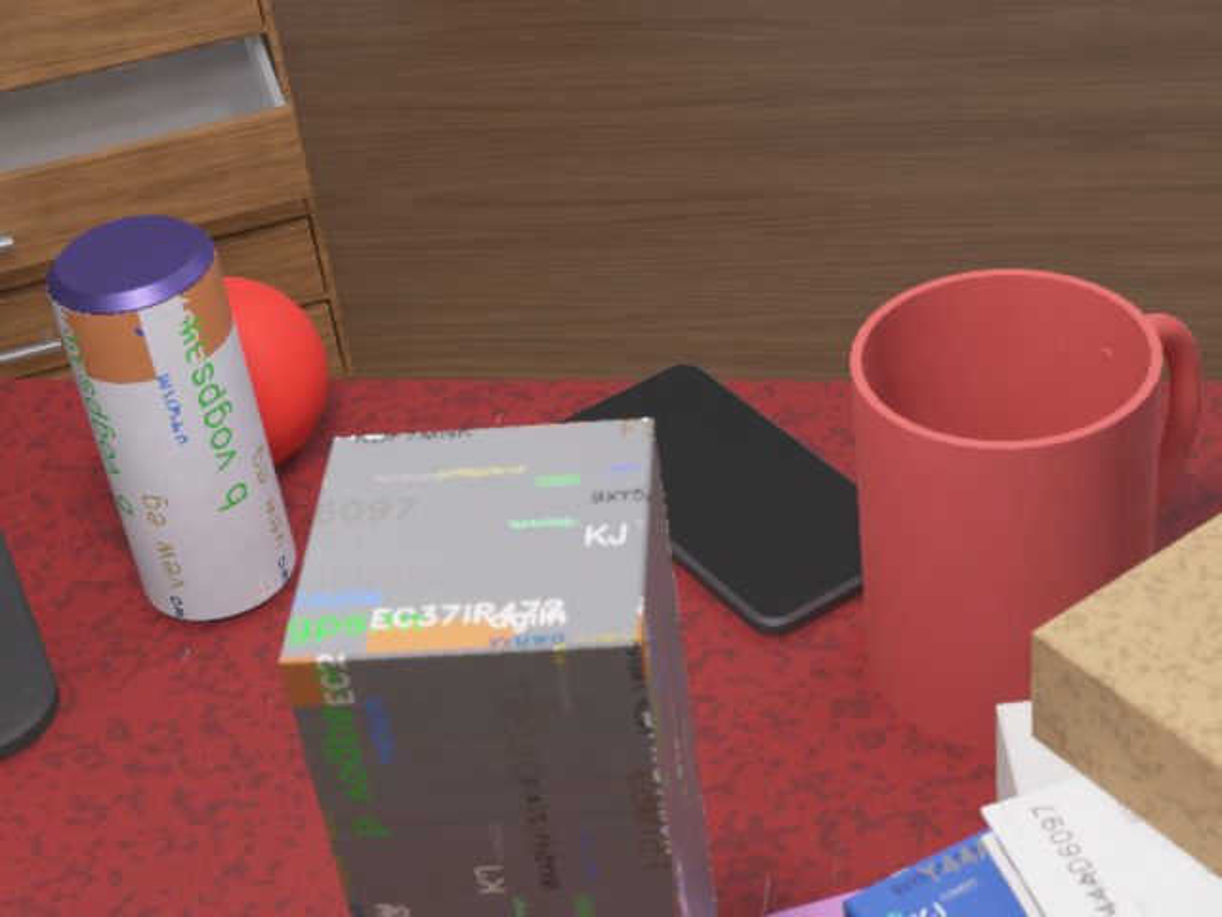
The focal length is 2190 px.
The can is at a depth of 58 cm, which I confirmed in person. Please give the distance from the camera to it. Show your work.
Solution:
Distance = 58.0 cm (from the question)
So the depth is 58.0 cm.
